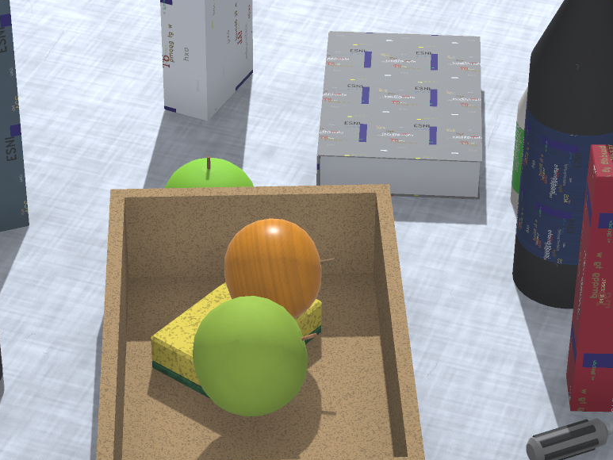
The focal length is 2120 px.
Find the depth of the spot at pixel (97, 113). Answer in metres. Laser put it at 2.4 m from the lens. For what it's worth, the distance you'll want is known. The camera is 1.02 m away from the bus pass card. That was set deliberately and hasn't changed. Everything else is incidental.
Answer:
2.4 m.
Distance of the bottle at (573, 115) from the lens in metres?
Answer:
About 1.98 m.
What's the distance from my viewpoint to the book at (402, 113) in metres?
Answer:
About 2.31 m.
